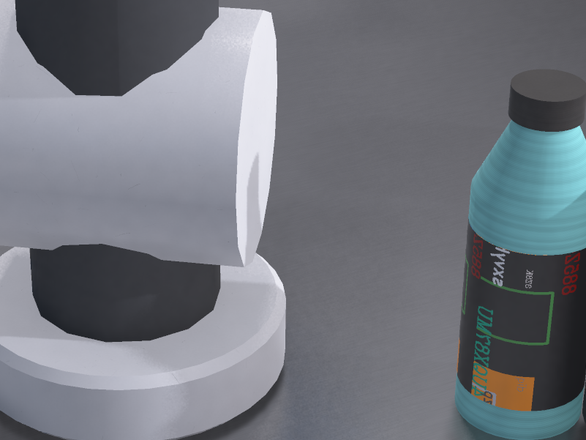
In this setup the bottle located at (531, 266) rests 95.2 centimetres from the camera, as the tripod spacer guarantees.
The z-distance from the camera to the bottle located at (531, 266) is 95.2 centimetres.
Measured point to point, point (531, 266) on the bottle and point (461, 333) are 7.8 centimetres apart.
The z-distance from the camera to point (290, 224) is 121.7 centimetres.
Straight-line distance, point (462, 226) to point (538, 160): 28.4 centimetres.
